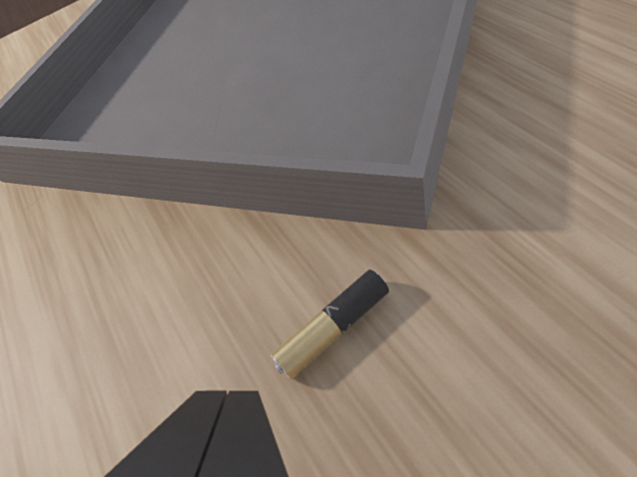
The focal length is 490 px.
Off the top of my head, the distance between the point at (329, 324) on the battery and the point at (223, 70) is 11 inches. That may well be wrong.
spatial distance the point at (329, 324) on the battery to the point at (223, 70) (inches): 6.9
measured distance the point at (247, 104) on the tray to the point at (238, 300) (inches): 4.4
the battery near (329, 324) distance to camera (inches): 6.2
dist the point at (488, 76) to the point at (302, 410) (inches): 6.7
